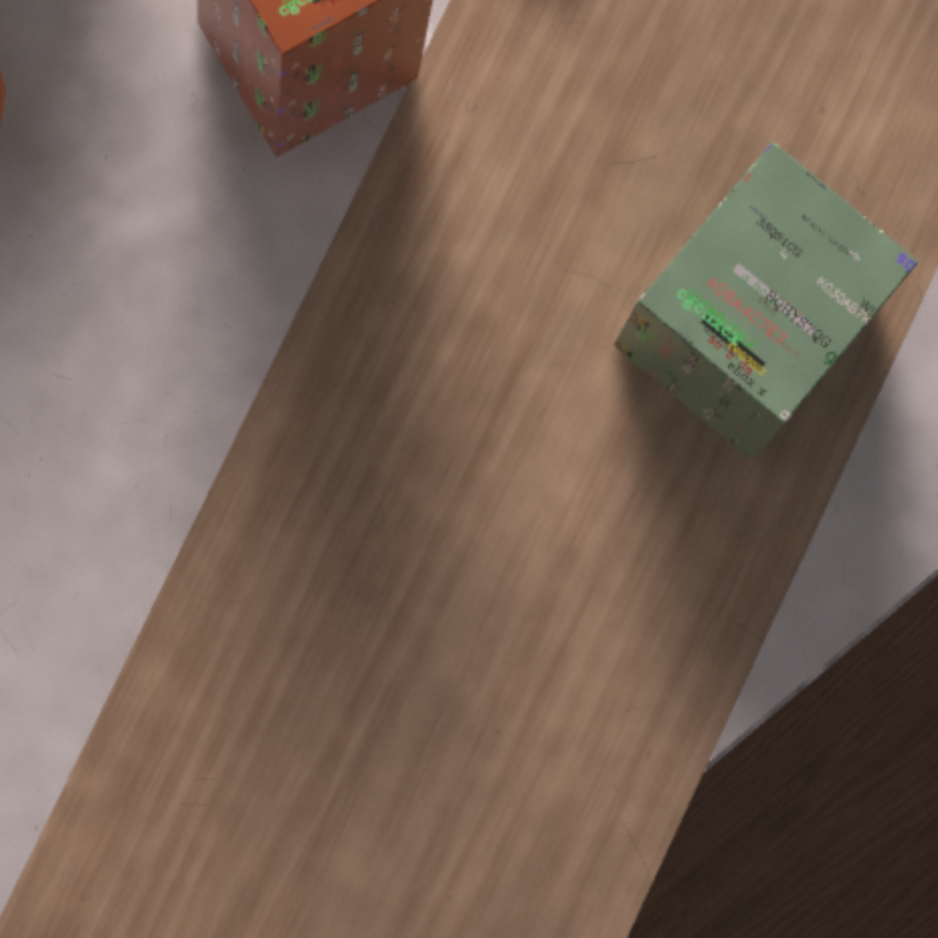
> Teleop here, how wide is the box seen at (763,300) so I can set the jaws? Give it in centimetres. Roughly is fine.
7 cm
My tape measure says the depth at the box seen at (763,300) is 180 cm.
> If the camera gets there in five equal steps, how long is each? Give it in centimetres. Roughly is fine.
36 cm
